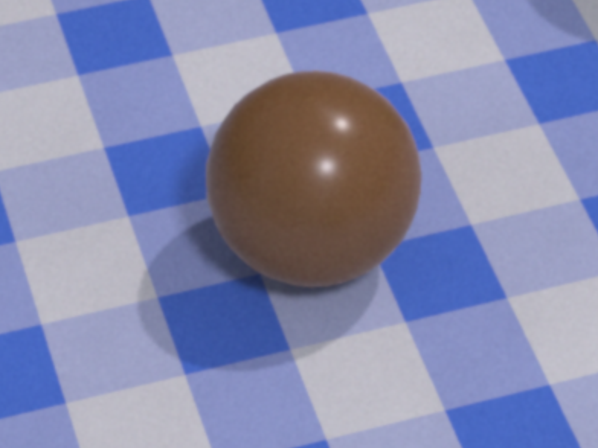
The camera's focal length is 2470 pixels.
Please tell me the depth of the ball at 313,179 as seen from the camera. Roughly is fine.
17 inches

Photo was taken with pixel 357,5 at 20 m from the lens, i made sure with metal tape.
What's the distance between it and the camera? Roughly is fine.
20 m can't be right. It looks like about 20 inches.

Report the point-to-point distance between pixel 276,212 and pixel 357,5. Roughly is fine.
4 inches

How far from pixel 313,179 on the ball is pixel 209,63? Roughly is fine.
3 inches

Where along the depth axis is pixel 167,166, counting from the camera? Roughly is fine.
19 inches

